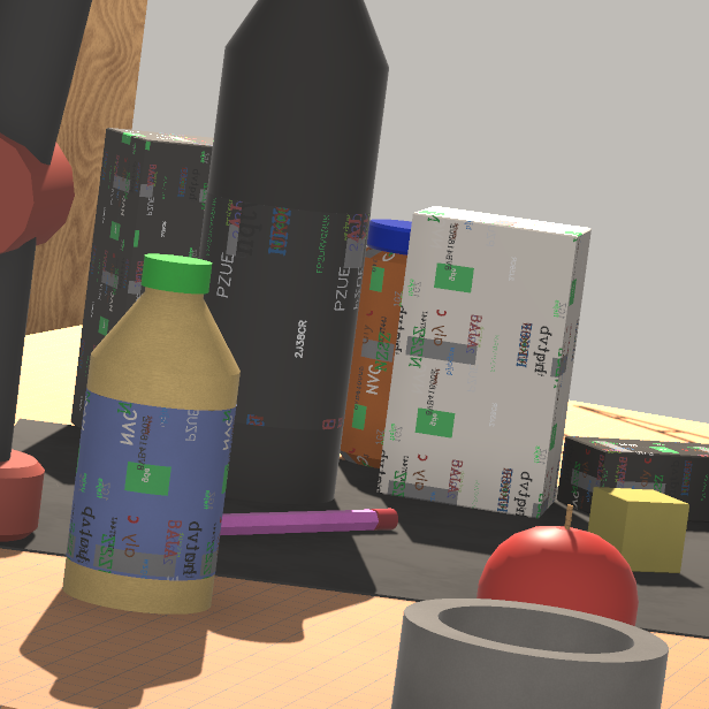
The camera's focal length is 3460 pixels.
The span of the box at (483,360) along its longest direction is 0.16 meters.
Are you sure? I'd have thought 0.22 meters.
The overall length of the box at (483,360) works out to 0.16 meters.
